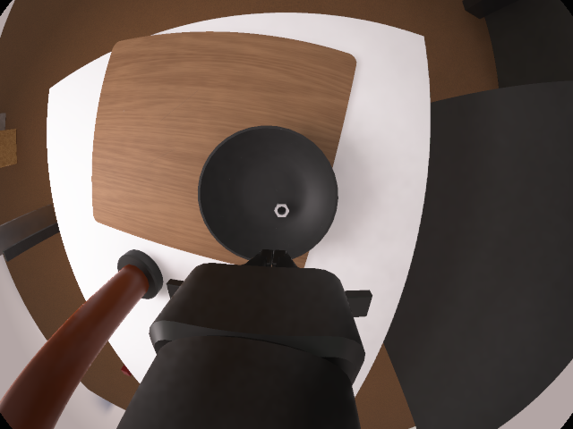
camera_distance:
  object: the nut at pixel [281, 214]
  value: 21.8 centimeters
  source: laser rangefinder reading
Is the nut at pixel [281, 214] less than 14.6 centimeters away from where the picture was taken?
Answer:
No
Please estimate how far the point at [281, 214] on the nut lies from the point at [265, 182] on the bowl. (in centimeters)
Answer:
3.5 centimeters
